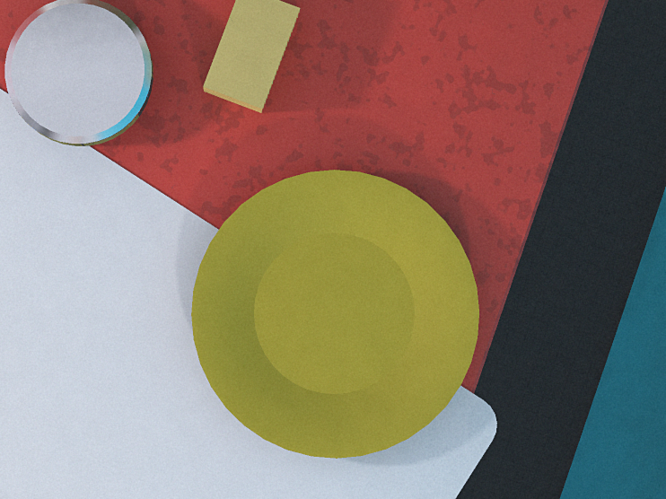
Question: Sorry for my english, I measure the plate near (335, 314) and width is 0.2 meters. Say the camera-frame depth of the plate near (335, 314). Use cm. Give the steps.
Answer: True size ≈ 20.0 cm (your figure)
Opposite edges: (234, 213), (436, 415)
Size in the image = √((436 - 234)² + (415 - 213)²) = 286 px
Focal length ≈ 2420 px
Distance = focal length × true size / size in the image = 2420 × 20.0 / 286 = 169.2 cm
